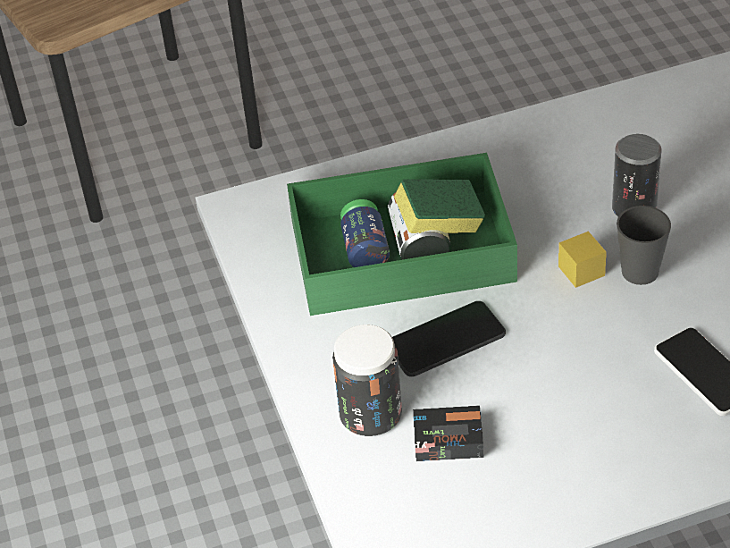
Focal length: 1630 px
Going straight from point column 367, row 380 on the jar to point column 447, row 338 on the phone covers 0.22 meters.
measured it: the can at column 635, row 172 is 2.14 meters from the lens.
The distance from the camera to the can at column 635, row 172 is 2.14 meters.
